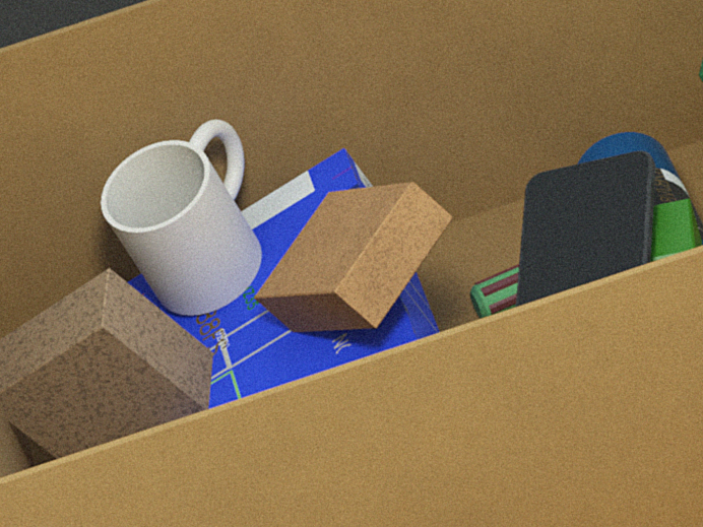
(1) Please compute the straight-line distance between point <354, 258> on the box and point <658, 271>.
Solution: ~0.23 metres
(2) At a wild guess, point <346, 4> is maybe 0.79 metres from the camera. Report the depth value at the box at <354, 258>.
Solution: ~2.34 metres
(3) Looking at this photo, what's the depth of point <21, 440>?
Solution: ~2.5 metres
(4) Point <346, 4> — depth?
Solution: ~2.52 metres
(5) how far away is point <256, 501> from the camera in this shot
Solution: ~2.21 metres
